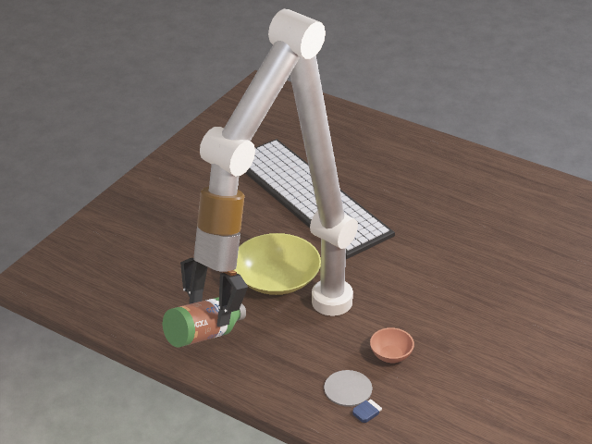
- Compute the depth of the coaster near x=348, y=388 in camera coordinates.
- ~7.2 feet
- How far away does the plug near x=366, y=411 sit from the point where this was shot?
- ~7.1 feet
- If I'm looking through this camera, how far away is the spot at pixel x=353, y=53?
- ~15.4 feet
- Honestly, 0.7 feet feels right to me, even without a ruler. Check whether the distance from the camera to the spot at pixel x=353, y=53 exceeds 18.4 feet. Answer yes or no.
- No
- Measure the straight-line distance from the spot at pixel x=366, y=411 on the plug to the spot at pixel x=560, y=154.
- ~7.3 feet
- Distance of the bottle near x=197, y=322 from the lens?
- ~6.5 feet
